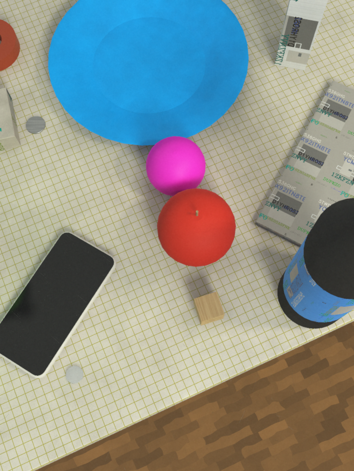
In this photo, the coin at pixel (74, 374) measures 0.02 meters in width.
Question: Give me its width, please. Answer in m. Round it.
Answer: 0.02 meters

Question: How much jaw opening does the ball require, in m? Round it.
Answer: 0.07 meters

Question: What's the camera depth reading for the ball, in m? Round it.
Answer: 0.68 meters

